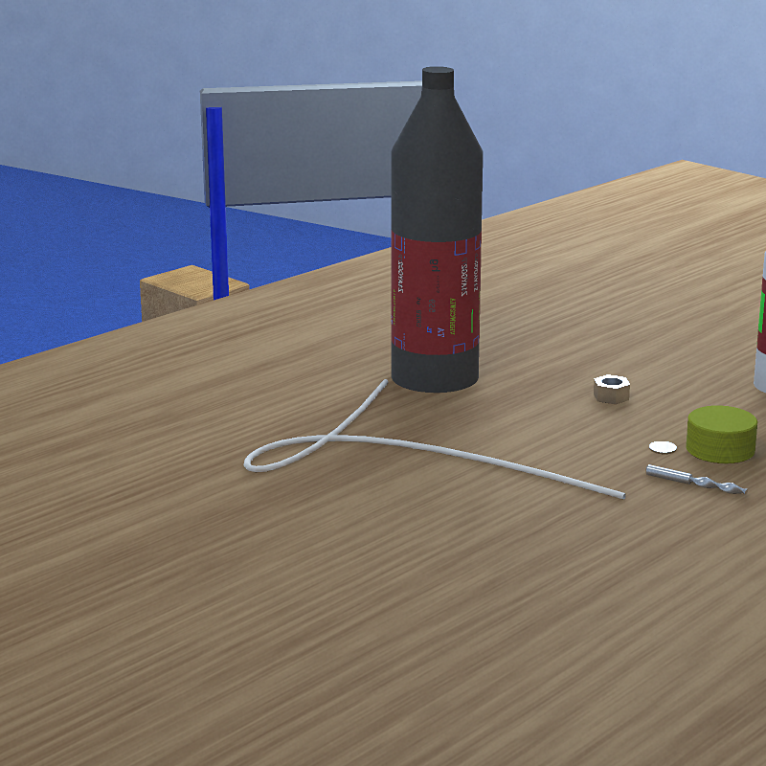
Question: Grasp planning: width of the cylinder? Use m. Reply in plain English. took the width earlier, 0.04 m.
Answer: Edge to edge, the cylinder spans 0.04 meters.

